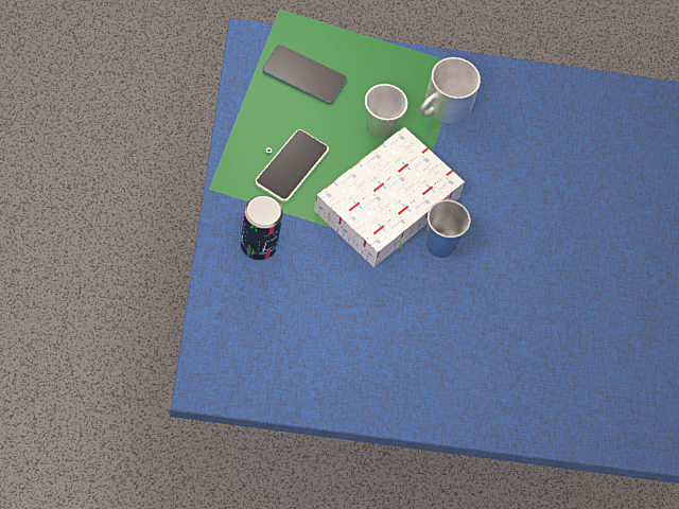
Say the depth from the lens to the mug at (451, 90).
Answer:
12 feet
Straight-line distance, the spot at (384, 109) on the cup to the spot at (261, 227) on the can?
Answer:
1.3 feet
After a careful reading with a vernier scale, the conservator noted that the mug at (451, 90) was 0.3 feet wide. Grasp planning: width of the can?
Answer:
0.2 feet
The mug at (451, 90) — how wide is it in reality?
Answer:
0.3 feet
